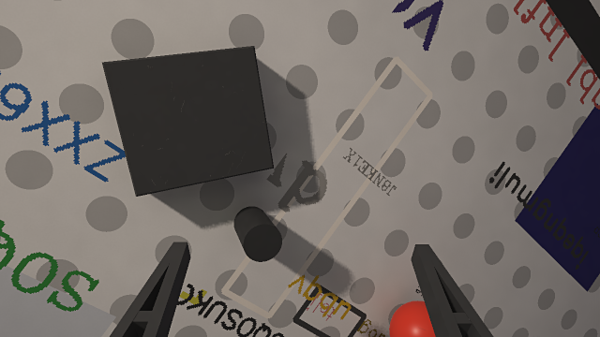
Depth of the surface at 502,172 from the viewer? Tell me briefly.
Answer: The distance from the camera to the surface at 502,172 is 25.9 centimeters.
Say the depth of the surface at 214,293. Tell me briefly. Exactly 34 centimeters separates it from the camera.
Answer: Along the camera's viewing axis, the surface at 214,293 is 34 centimeters out.
